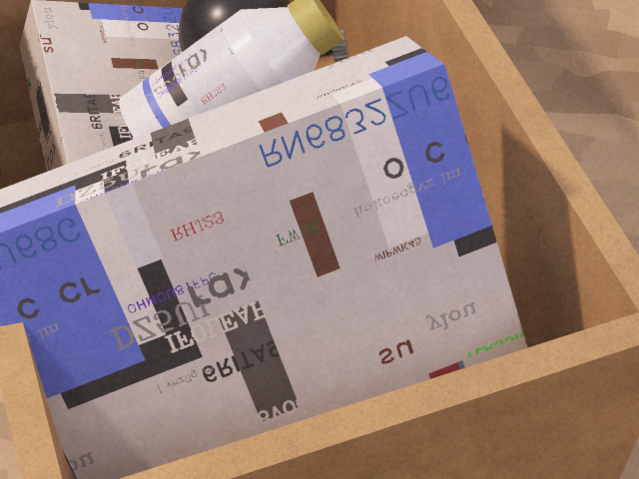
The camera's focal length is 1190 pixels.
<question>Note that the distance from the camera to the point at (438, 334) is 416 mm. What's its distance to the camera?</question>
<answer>416 mm</answer>
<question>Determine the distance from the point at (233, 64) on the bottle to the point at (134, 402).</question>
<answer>143 mm</answer>
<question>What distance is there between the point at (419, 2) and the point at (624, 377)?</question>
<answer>193 mm</answer>
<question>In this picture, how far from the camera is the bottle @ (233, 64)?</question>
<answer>468 mm</answer>
